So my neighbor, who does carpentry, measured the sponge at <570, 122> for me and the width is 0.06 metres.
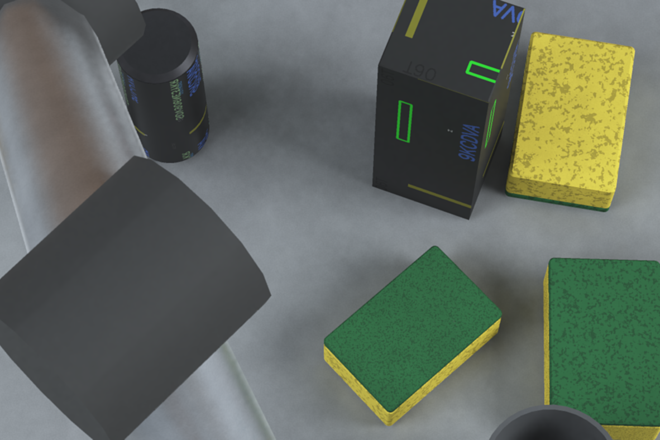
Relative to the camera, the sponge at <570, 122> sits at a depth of 1.15 metres.
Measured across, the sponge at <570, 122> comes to 0.06 metres.
